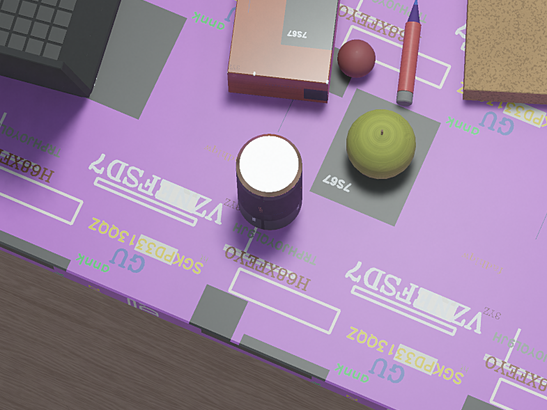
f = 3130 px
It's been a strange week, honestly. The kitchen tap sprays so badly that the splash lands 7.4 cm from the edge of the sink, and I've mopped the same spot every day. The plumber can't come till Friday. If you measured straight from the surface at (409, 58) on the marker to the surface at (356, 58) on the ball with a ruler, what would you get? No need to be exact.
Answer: approx. 6 cm
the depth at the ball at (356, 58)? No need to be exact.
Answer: approx. 322 cm
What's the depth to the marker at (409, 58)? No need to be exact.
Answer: approx. 324 cm
